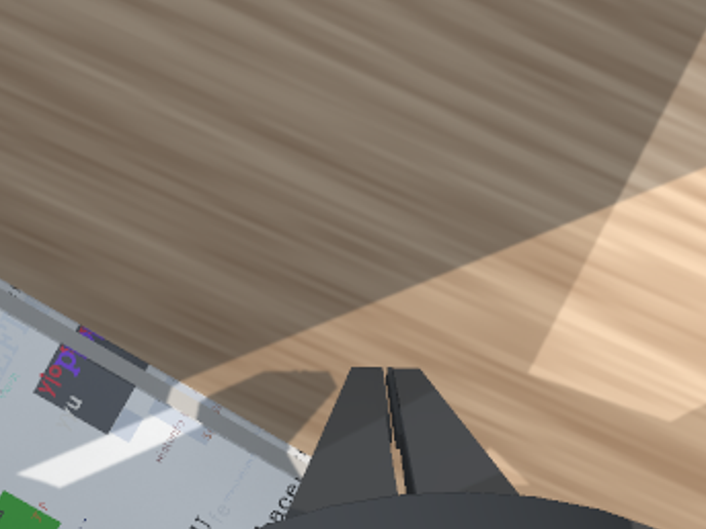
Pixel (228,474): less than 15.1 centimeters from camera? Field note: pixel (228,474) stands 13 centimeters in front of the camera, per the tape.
yes
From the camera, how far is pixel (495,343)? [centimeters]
13.7
